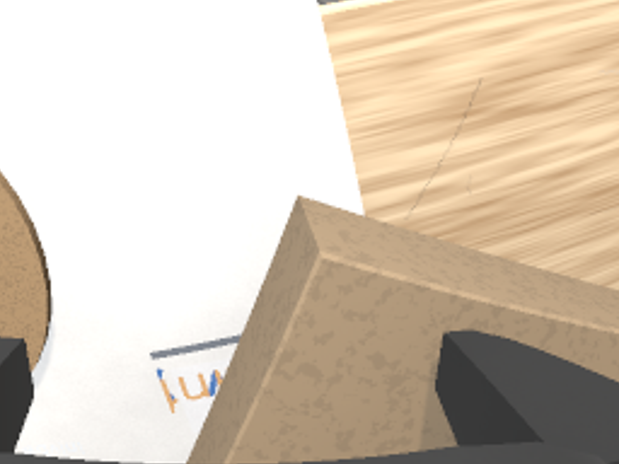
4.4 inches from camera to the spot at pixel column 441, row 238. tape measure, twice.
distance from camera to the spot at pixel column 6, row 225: 3.8 inches.
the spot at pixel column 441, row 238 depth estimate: 4.4 inches.
